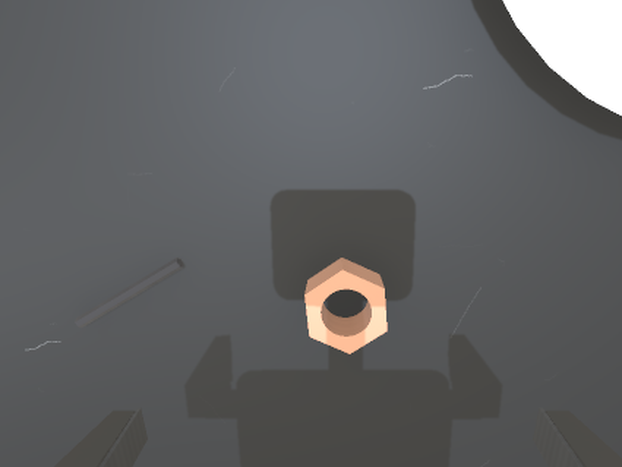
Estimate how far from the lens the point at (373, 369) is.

174 mm

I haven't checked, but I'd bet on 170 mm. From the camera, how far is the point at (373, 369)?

174 mm

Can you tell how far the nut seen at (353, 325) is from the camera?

159 mm

